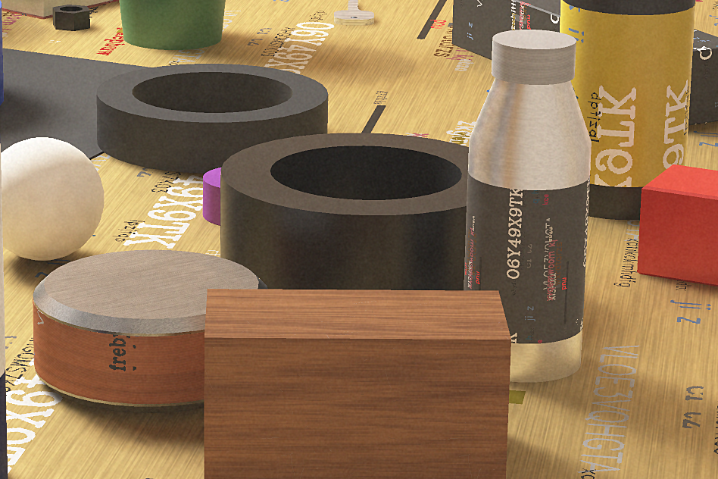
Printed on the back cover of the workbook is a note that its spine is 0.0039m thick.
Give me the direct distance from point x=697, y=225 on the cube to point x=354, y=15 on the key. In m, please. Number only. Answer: 0.475
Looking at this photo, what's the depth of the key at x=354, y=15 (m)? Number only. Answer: 1.503
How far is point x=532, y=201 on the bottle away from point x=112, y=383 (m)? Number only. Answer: 0.162
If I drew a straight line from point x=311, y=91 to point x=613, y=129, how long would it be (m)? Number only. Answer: 0.175
